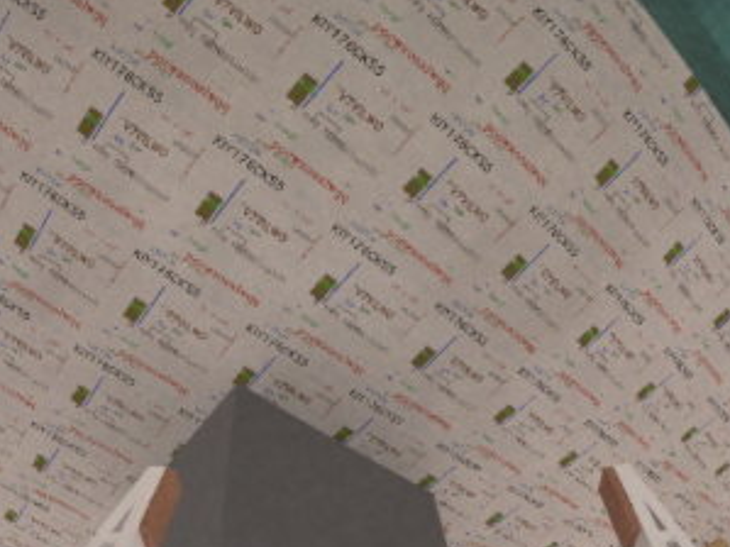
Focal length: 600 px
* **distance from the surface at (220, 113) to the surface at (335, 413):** 0.735m
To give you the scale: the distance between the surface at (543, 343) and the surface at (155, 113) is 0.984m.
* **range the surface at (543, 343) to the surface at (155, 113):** 0.984m
